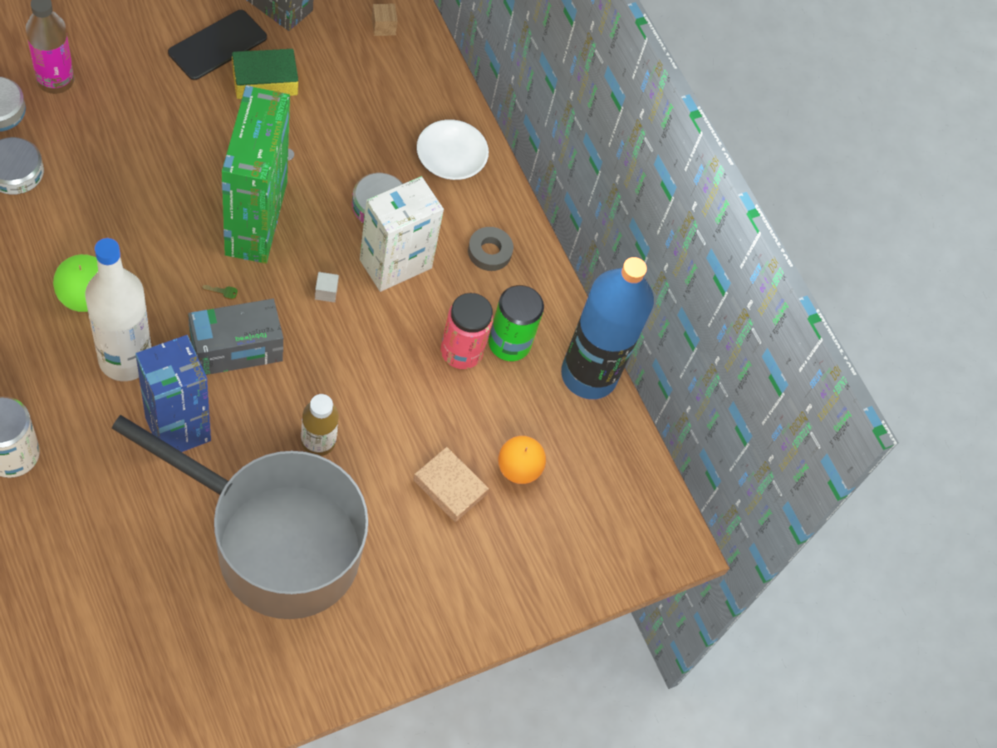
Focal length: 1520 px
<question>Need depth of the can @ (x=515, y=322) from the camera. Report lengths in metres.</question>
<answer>2.17 m</answer>
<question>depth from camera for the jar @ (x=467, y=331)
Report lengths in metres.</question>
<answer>2.15 m</answer>
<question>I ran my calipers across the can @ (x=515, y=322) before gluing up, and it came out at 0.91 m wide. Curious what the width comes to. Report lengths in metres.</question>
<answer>I think there's been a mix-up: it looks like 0.06 m, not 0.91 m.</answer>
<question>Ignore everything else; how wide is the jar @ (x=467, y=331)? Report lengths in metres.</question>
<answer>0.06 m</answer>
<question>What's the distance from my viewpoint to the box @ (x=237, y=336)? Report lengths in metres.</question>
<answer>2.15 m</answer>
